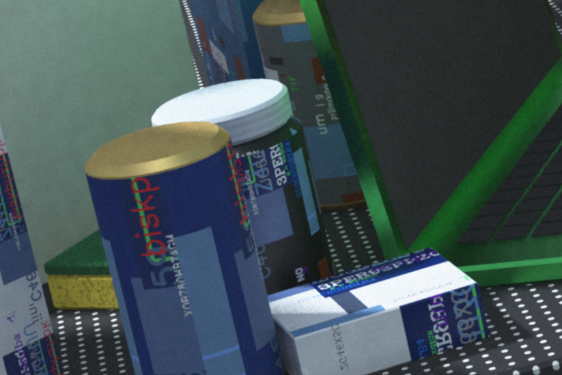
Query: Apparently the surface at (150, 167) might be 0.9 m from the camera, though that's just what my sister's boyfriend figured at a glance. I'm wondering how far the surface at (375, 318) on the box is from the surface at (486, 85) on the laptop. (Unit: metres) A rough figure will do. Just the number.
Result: 0.3
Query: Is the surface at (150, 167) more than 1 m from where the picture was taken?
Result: yes
